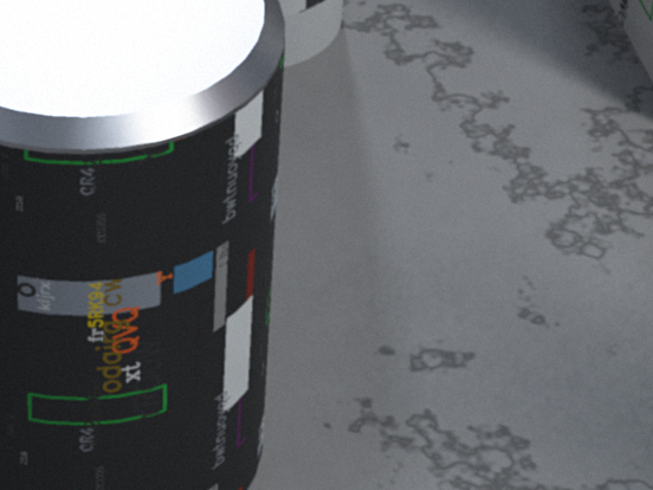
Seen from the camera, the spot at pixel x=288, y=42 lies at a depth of 26.7 inches.
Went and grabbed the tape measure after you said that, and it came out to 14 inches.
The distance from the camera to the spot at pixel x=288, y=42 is 14 inches.
